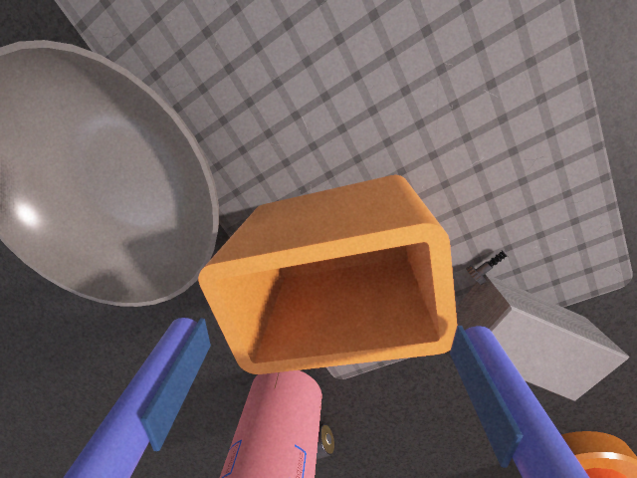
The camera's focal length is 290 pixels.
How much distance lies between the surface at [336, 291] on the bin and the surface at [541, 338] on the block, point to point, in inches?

Around 5 inches.

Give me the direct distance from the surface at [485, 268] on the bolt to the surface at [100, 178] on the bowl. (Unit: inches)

Around 10.6 inches.

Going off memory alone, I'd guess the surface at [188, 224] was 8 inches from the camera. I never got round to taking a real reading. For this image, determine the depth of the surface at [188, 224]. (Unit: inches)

Around 8.1 inches.

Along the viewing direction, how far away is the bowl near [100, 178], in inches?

Around 8 inches.

